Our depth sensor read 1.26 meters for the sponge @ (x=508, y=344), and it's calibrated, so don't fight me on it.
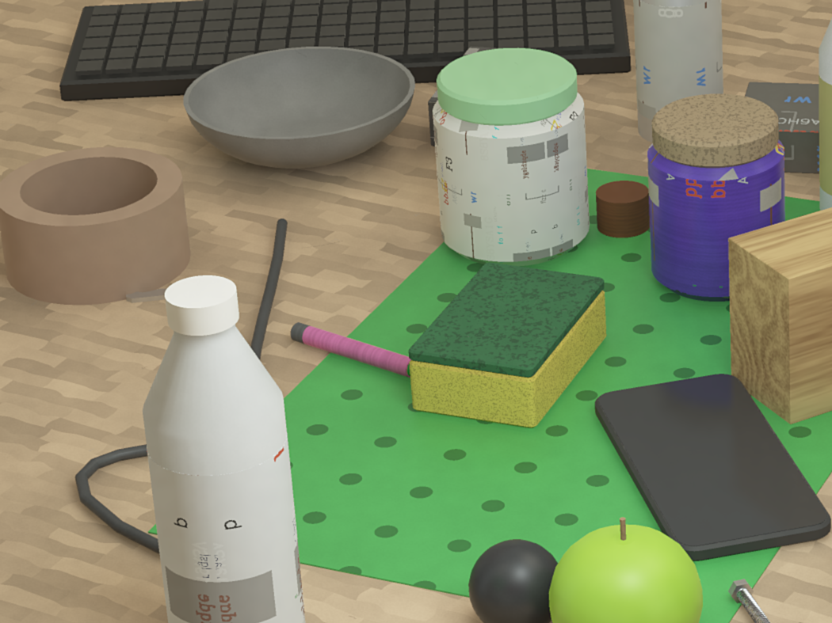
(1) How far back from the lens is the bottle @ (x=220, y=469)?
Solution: 1.06 meters from the camera.
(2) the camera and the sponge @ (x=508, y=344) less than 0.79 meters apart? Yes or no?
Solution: No.
